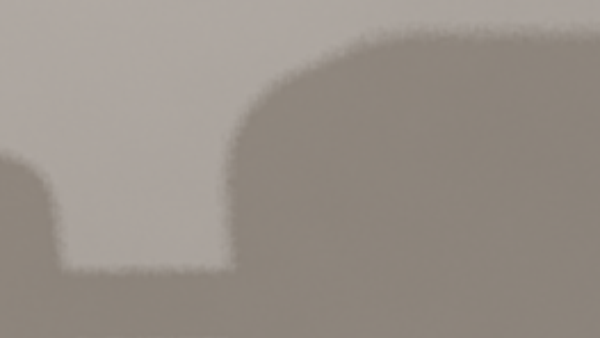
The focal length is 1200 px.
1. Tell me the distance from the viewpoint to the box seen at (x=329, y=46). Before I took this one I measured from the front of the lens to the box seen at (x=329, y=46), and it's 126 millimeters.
The depth is 126 millimeters.
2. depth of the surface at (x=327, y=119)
130 millimeters.
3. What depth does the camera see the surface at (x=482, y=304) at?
Depth: 139 millimeters.
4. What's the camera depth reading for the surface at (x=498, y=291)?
138 millimeters.
